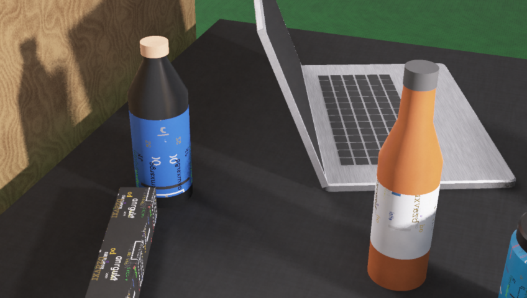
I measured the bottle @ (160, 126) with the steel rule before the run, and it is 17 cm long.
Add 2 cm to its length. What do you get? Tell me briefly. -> It works out to 19 cm.
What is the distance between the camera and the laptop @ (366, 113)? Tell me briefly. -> It's 89.2 cm away.
